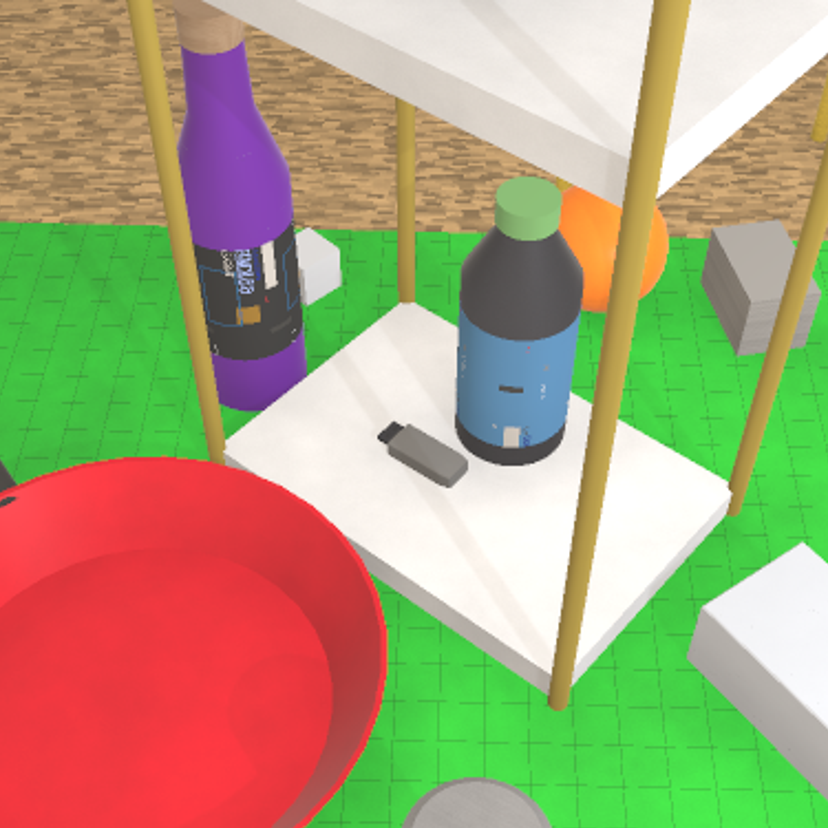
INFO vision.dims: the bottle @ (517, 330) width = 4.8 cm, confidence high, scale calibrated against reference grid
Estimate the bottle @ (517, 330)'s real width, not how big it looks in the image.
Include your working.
True size = 4.8 cm (as stated)
There's nothing to calculate: the width is 4.8 cm.
